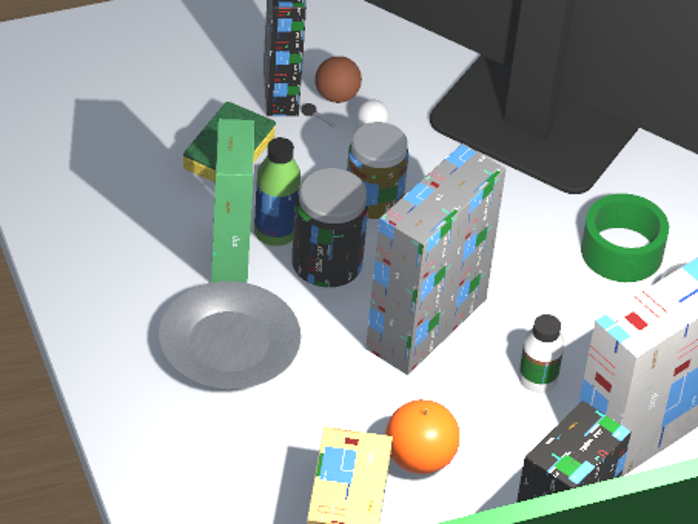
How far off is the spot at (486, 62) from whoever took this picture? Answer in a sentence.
The depth is 3.41 meters.
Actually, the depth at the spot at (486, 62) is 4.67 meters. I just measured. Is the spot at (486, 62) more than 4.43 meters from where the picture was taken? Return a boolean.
true
